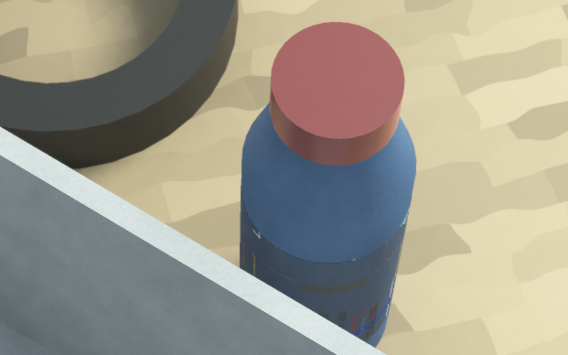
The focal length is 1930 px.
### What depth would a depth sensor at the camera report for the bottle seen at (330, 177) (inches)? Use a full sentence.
The camera depth at the bottle seen at (330, 177) is 17.4 inches.

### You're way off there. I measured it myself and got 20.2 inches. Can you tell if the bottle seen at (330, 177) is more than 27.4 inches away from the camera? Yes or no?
no

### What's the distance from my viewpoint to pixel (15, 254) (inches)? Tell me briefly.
The z-distance from the camera to pixel (15, 254) is 22.2 inches.

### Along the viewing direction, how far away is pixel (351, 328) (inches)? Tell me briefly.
Measured from the camera, pixel (351, 328) is 23.3 inches away.

